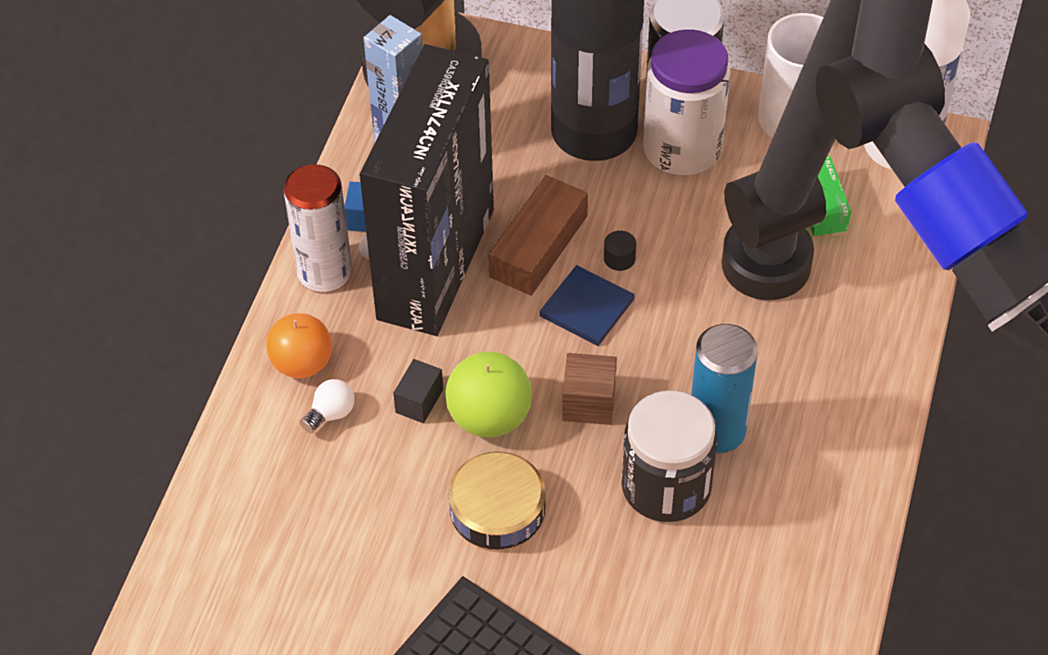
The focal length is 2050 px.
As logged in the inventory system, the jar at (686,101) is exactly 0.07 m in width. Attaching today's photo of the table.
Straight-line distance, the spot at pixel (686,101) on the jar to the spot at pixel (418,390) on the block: 0.34 m.
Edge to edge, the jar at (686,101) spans 0.07 m.
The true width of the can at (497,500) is 0.07 m.
